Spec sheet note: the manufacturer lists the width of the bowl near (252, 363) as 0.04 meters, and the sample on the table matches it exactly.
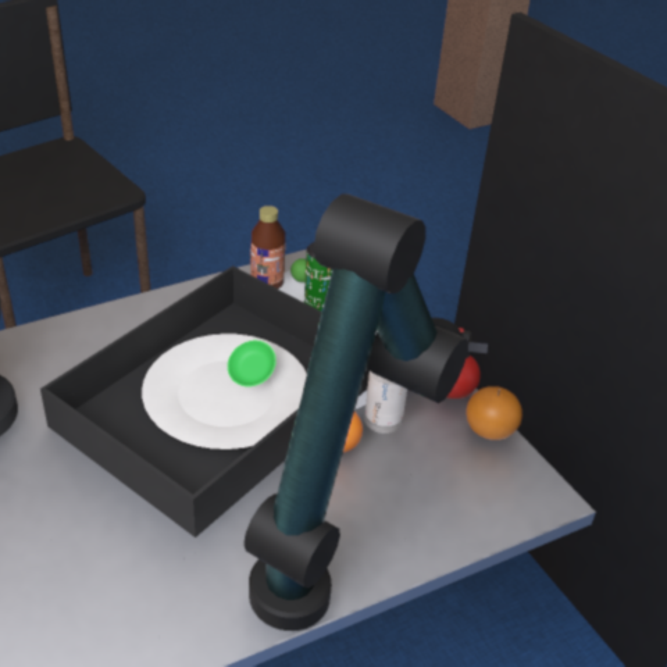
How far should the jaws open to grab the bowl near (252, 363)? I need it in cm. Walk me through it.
Real size = 4.0 cm (given)
No estimate is needed, so the answer is 4.0 cm.
